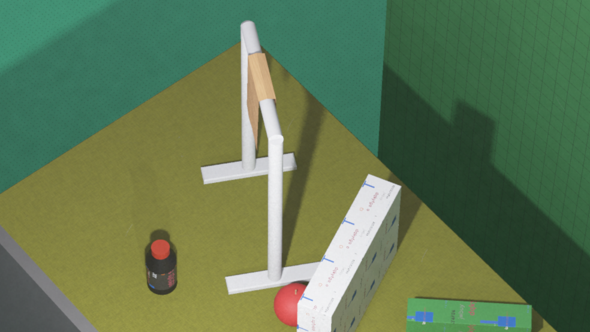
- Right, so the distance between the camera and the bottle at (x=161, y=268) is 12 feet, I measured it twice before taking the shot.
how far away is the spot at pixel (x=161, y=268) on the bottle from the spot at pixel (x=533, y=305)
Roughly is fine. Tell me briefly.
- 3 feet
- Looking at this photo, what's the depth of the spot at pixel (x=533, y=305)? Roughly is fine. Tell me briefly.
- Depth: 14 feet.
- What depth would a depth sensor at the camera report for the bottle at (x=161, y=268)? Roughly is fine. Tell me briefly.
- It's 12 feet away.
